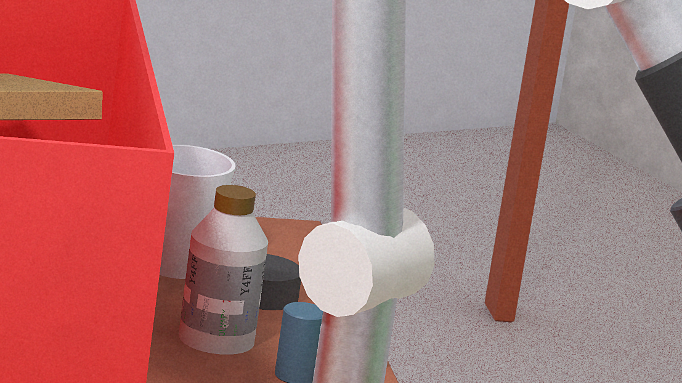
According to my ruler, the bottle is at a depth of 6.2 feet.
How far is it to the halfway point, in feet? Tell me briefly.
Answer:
It works out to 3.1 feet.
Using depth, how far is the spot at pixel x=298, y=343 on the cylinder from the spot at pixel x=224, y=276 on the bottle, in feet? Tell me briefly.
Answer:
Straight line: 0.2 feet.
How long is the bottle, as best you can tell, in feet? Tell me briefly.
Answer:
0.4 feet.
